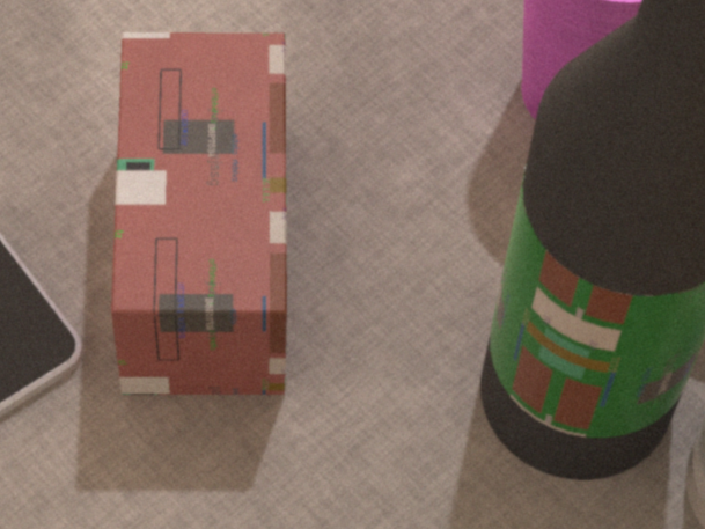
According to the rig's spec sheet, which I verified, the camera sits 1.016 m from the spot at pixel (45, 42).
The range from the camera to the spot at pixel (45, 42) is 1.016 m.
